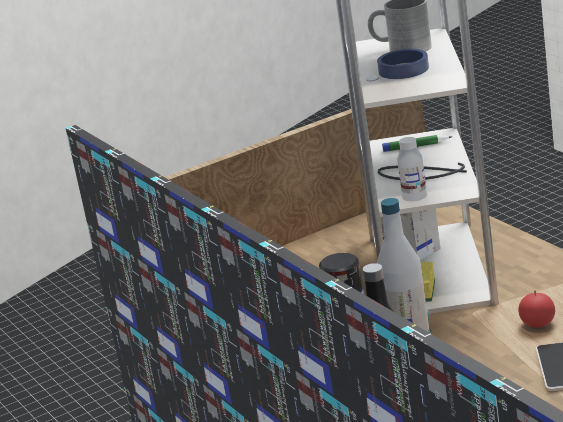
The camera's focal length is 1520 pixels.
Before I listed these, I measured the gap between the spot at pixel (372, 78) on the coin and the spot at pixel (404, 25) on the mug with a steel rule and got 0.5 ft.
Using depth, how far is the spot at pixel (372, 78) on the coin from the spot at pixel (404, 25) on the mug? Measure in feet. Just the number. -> 0.5
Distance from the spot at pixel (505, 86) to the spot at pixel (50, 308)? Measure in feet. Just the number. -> 7.7
